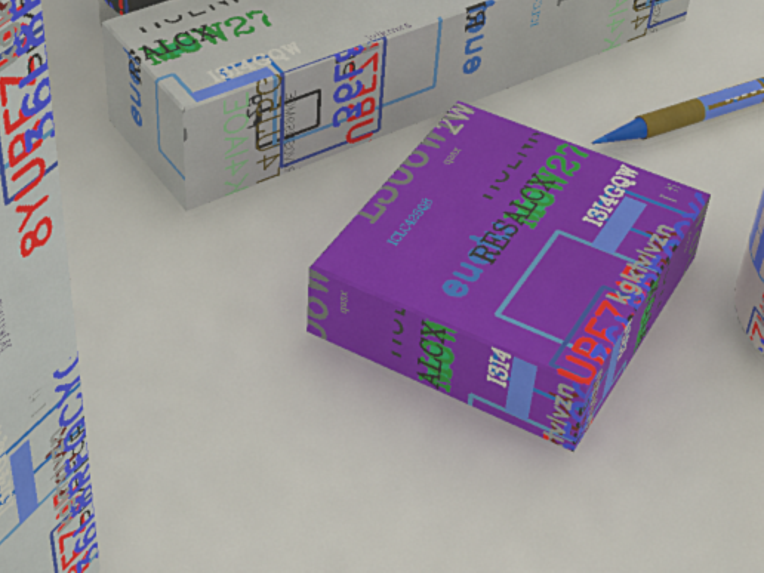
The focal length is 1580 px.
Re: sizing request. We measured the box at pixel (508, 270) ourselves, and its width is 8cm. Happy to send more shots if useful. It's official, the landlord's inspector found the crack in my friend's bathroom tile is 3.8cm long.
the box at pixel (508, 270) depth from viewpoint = 40cm
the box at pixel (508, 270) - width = 8cm
